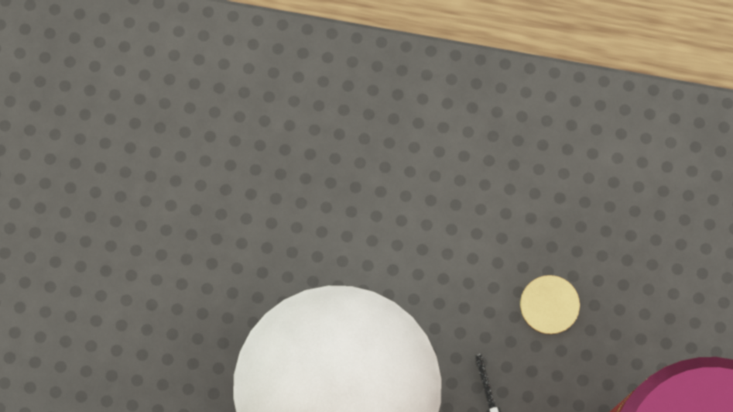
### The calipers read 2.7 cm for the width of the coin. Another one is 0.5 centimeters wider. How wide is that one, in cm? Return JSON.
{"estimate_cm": 3.2}

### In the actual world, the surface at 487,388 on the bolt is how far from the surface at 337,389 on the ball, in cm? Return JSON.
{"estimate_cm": 11.3}

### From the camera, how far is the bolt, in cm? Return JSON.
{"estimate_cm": 105.2}

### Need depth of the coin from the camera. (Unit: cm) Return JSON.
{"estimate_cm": 106.1}

